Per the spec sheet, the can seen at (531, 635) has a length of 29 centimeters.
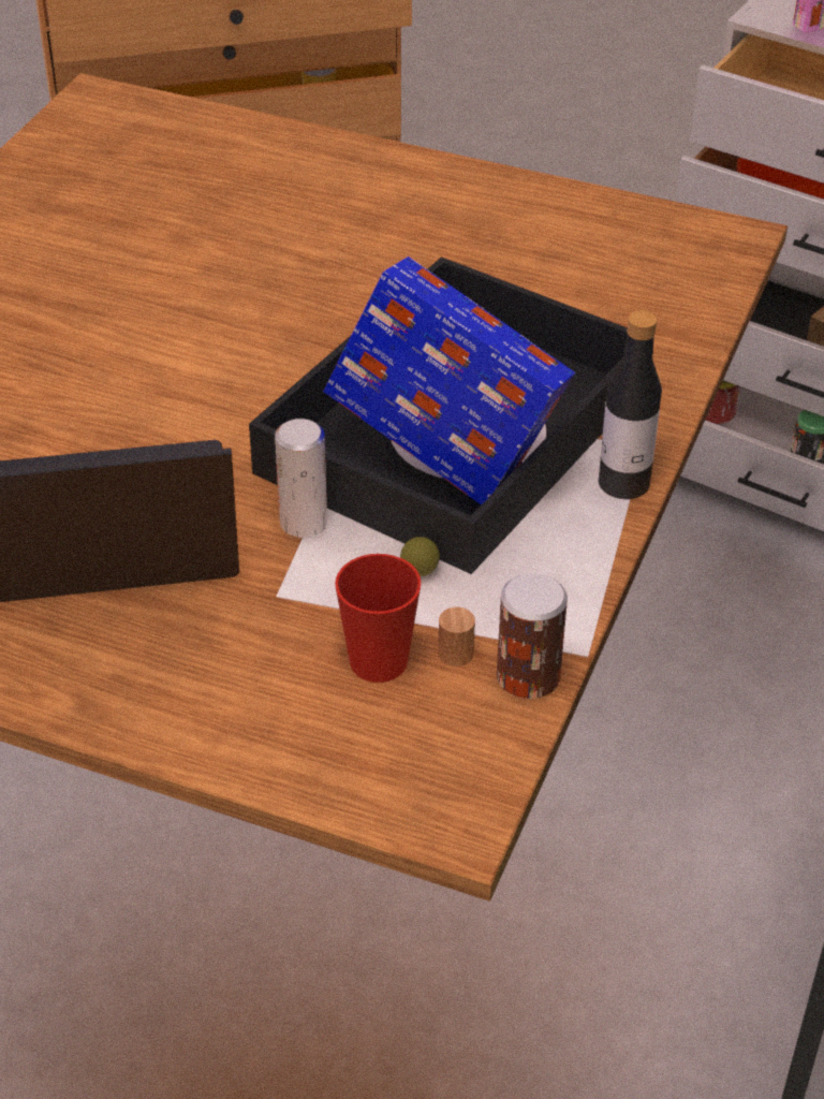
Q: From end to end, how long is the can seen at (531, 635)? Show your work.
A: Actual span ≈ 29.0 cm (given)
There's nothing to calculate: the length is 29.0 cm.
